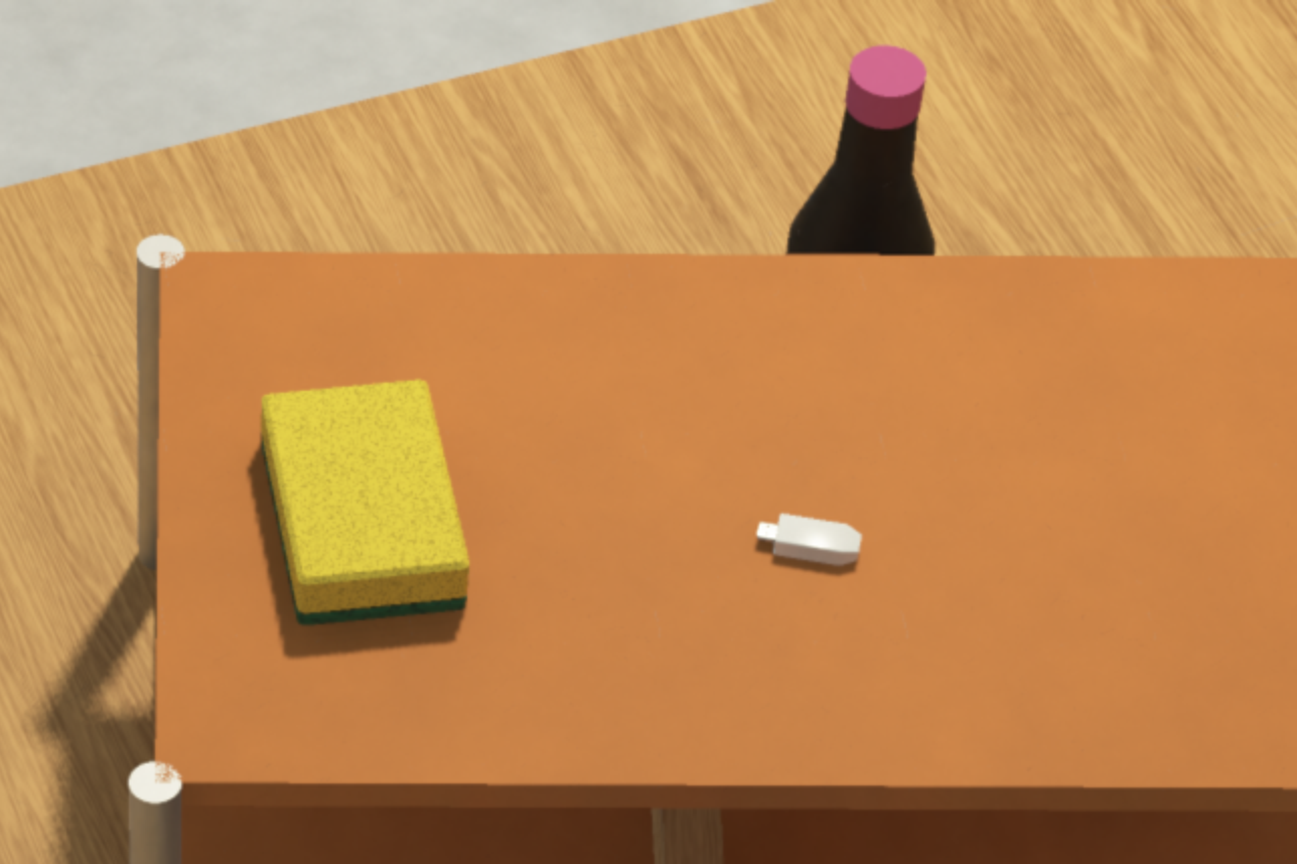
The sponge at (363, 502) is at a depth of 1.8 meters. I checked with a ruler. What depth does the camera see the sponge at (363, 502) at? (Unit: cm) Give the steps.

Depth = 180.0 cm (your figure)
No estimate is needed, so the answer is 180.0 cm.
